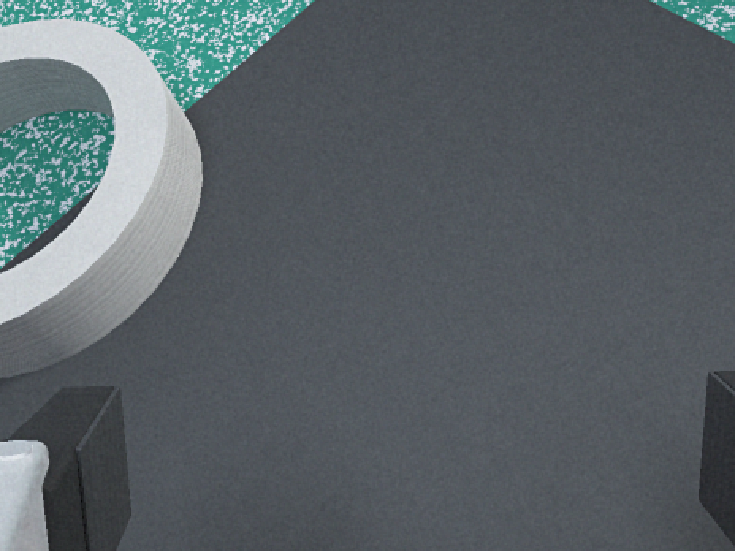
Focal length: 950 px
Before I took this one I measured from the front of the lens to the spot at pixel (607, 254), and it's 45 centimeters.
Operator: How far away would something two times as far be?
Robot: That comes to 90 centimeters.
